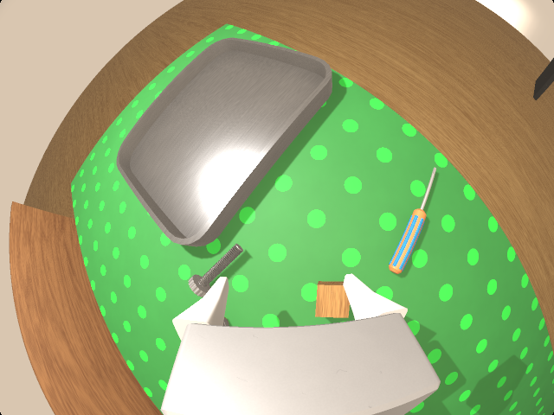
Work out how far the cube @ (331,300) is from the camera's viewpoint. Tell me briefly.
It's about 182 millimeters away.
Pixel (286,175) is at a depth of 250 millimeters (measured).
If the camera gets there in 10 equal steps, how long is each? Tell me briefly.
Going by the figure you gave, it's 25 millimeters.
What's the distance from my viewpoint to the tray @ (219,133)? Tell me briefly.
That's 284 millimeters.
